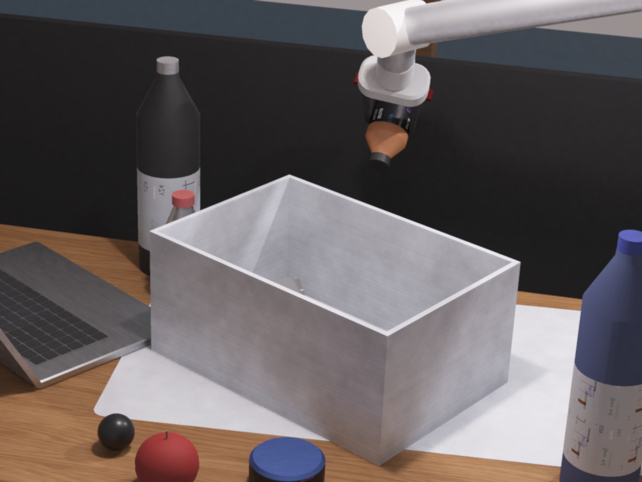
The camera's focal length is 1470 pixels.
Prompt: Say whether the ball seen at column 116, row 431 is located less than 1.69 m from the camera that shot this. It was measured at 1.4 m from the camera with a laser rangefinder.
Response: yes

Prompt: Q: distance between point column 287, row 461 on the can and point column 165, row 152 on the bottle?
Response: about 0.47 m

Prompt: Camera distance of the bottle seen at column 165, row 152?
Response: about 1.68 m

